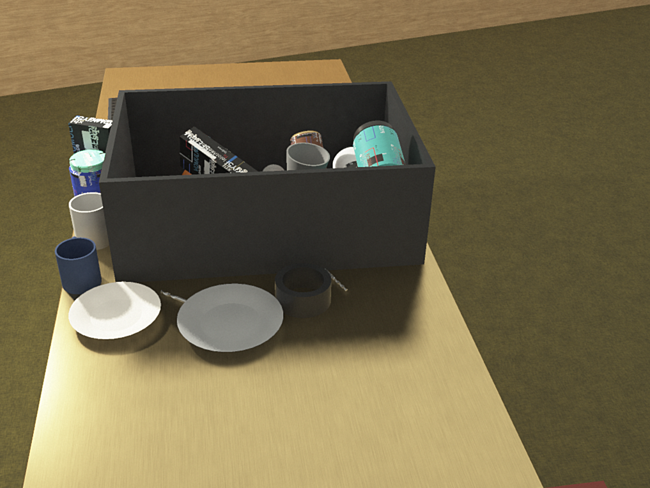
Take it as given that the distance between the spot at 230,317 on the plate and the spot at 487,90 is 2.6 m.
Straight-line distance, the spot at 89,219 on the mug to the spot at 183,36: 2.45 m.
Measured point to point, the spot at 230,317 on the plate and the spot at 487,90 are 2.6 m apart.
